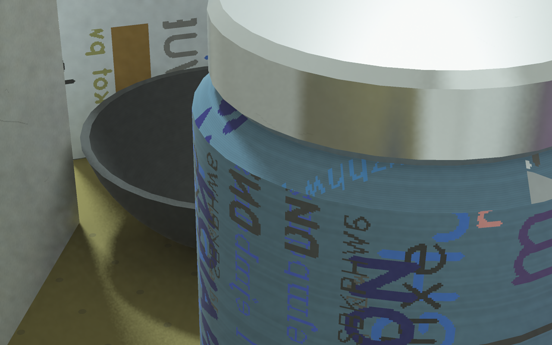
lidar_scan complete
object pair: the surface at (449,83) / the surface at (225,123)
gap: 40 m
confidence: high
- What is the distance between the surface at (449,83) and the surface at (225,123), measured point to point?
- That 40 m doesn't fit this picture. I'd estimate 40 millimeters.
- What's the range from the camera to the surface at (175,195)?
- 344 millimeters
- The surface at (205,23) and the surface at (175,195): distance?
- 70 millimeters
